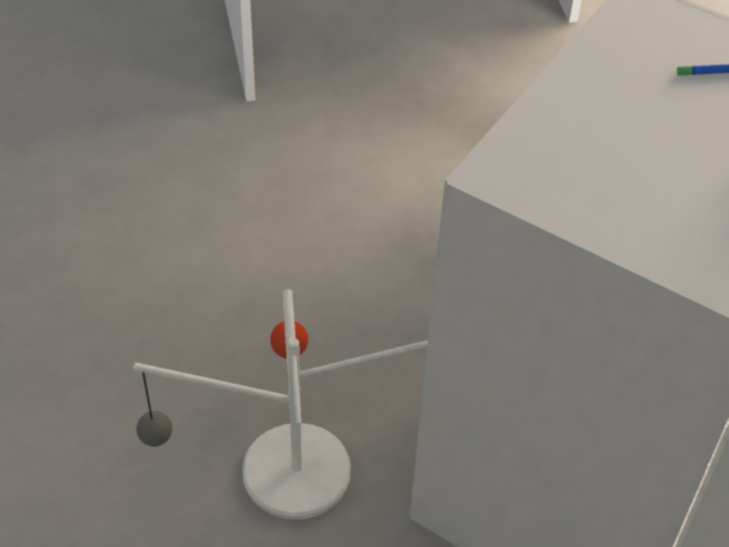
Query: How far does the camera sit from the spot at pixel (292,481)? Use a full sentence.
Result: Seen from the camera, the spot at pixel (292,481) lies at a depth of 146.9 cm.
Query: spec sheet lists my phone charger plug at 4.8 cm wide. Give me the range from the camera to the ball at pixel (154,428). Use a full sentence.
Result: The distance between the lens and the ball at pixel (154,428) is 137.6 cm.
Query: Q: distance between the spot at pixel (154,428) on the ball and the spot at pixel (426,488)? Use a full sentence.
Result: The Euclidean distance from the spot at pixel (154,428) on the ball to the spot at pixel (426,488) measures 30.8 cm.
